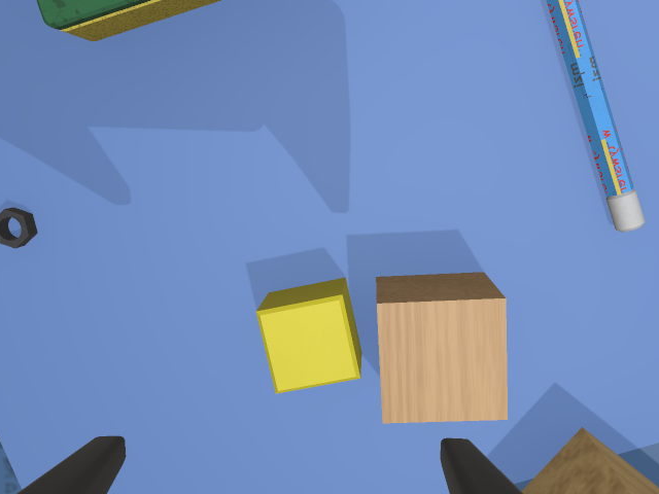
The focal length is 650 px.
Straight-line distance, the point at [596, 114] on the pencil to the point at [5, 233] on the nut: 21.4 cm.
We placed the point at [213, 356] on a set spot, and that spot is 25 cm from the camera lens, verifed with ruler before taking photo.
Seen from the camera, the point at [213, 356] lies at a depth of 25 cm.
